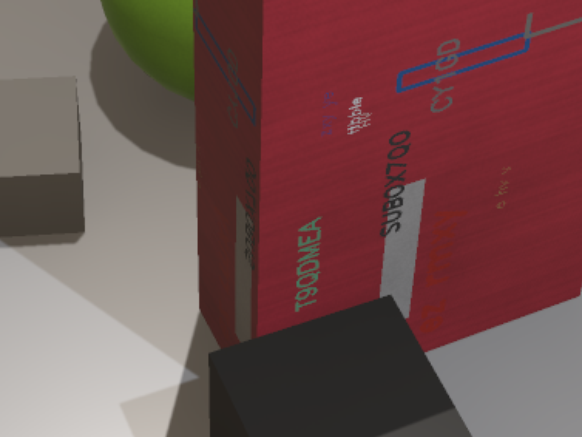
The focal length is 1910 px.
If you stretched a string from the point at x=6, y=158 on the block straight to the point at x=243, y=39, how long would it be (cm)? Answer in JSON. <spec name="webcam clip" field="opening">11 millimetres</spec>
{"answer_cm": 12}
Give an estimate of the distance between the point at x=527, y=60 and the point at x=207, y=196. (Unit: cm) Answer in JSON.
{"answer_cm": 7.9}
